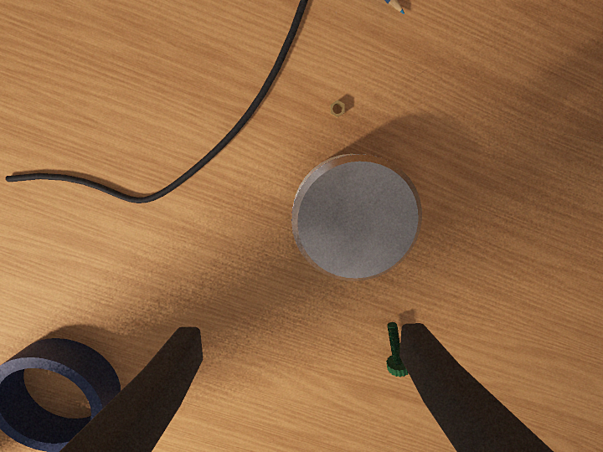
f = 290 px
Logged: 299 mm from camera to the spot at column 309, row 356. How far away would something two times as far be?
598 mm

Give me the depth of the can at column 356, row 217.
219 mm

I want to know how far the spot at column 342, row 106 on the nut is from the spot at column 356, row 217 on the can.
90 mm

